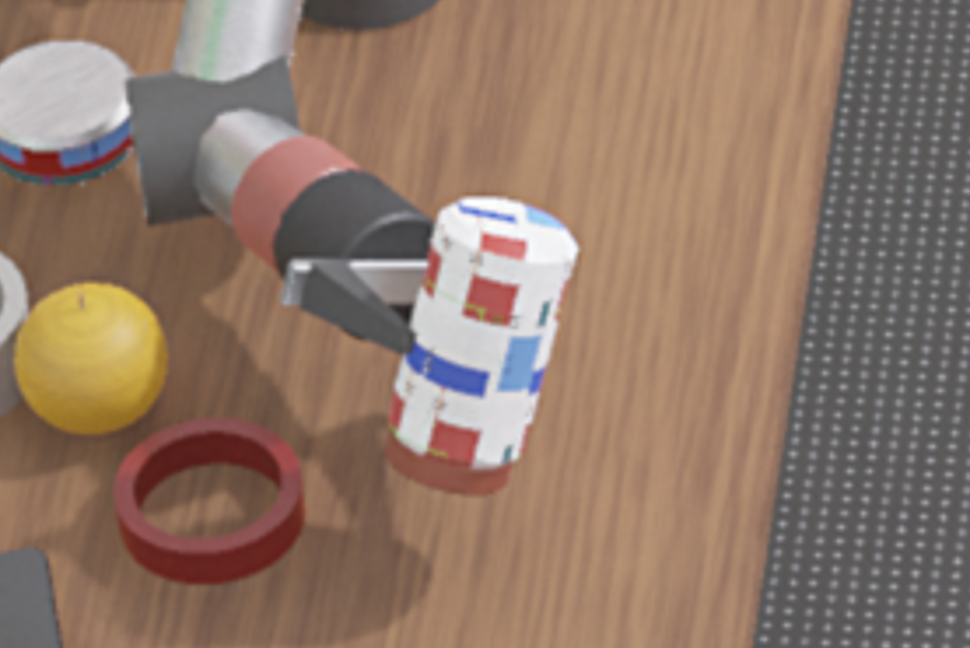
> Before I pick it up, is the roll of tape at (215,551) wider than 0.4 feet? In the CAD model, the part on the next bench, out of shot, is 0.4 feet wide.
no
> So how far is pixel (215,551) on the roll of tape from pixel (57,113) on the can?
about 1.1 feet
